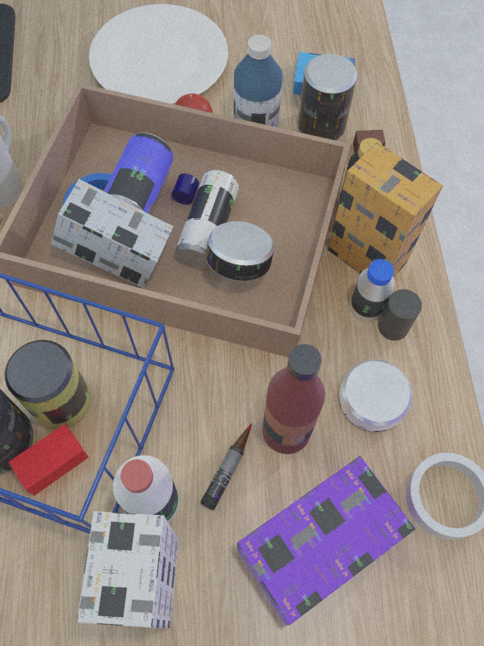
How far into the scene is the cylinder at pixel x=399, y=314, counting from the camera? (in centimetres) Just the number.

79.1

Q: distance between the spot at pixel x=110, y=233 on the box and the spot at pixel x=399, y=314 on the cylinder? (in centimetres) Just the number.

36.8

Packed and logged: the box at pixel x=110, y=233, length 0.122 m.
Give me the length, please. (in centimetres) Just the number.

12.2

